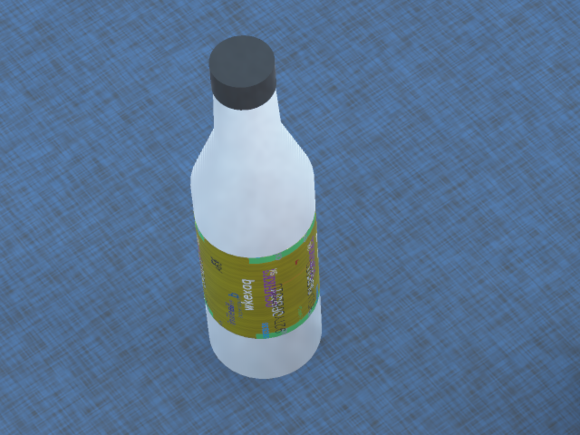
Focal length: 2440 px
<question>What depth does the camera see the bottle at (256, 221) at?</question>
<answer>The bottle at (256, 221) has a depth from the camera of 1.16m.</answer>
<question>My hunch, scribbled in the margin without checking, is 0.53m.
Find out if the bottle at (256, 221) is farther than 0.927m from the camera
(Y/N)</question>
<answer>Y</answer>
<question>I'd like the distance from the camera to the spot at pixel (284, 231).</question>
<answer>The distance between the lens and the spot at pixel (284, 231) is 1.172m.</answer>
